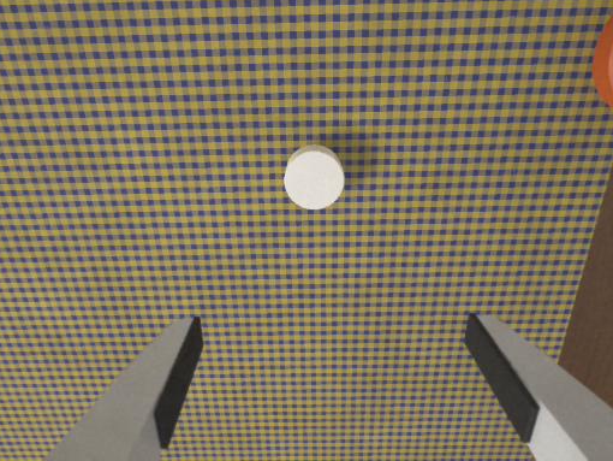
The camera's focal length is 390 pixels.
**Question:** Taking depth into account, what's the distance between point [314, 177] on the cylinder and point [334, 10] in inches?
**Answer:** 4.6 inches

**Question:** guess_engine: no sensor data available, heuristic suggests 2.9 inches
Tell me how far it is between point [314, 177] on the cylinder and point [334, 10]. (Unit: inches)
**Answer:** 4.6 inches

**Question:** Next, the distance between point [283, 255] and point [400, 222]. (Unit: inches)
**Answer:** 4.2 inches

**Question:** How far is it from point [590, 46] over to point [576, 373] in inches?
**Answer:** 52.6 inches

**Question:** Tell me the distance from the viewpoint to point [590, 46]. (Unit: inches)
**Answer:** 11.2 inches

